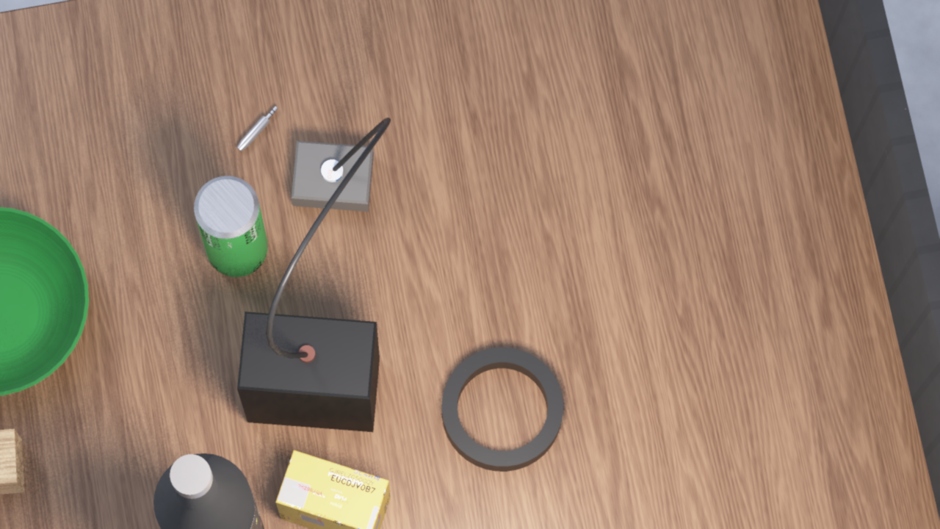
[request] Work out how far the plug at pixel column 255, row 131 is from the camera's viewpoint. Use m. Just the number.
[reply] 2.48
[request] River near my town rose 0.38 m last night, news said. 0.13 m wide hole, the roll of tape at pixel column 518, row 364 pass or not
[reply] yes
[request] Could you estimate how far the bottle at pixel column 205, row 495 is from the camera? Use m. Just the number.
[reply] 2.12
